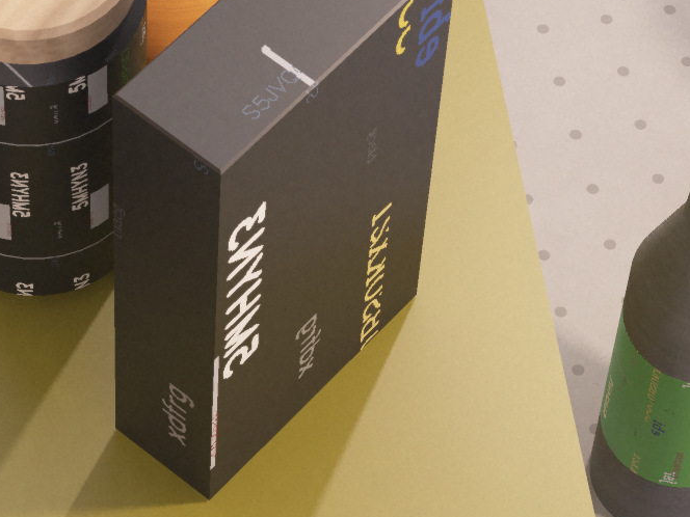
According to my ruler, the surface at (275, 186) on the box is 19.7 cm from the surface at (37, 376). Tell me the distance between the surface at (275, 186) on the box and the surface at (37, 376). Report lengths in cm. 19.7 cm
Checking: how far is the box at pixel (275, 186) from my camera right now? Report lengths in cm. about 118.8 cm
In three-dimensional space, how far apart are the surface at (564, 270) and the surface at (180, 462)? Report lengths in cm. about 55.9 cm
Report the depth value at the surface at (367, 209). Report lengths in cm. about 127.4 cm
